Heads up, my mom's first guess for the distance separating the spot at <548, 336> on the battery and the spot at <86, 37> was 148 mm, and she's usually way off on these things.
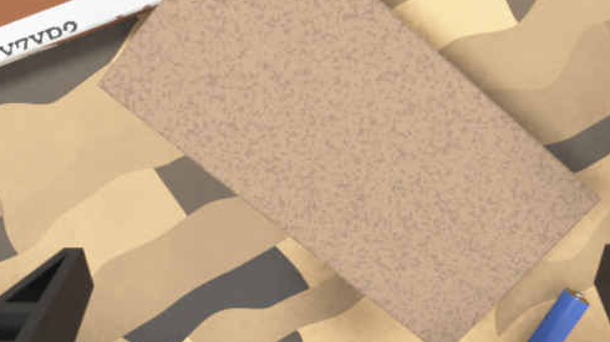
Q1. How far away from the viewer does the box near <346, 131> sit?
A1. Somewhere near 177 mm.

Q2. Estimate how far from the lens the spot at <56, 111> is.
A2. Somewhere near 229 mm.

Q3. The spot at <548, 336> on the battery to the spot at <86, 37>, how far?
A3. Somewhere around 200 mm.

